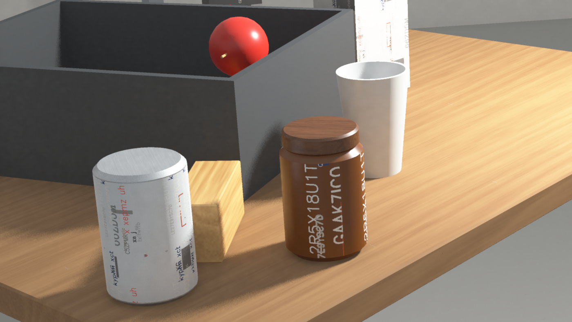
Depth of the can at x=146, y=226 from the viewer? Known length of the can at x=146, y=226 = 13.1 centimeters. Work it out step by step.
Actual span = 13.1 cm, as given
Edges: (137, 148), (155, 305)
Span in the image = √((155 − 137)² + (305 − 148)²) = 158 px
Focal length ≈ 1230 px
Depth = focal length × actual span / span in the image = 1230 × 13.1 / 158 = 102.0 cm
